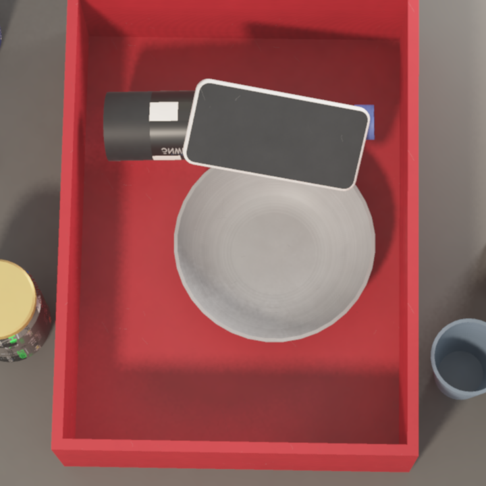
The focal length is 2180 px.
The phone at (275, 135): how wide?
0.07 m
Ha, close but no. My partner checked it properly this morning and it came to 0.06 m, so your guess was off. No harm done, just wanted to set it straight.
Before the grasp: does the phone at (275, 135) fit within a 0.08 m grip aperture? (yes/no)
Yes
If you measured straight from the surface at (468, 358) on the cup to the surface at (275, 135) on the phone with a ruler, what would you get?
0.22 m
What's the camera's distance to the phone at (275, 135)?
1.51 m
